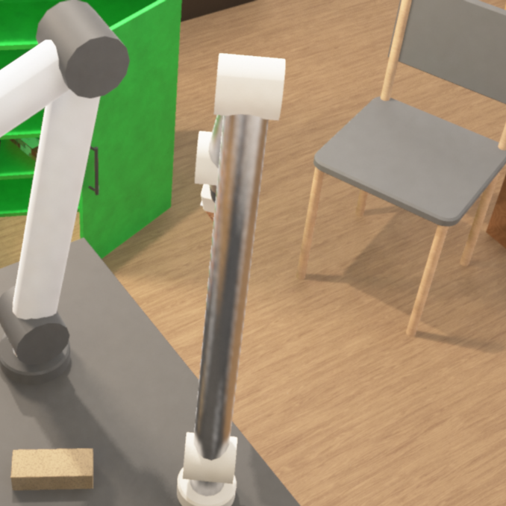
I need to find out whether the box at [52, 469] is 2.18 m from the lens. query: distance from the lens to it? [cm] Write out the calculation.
Real size ≈ 6.6 cm
Endpoints: (51, 449), (52, 489)
Size in pixels = √((52 − 51)² + (489 − 449)²) = 40 px
Focal length ≈ 1010 px
Depth = focal length × real size ÷ size in pixels = 1010 × 6.6 ÷ 40 = 166.7 cm
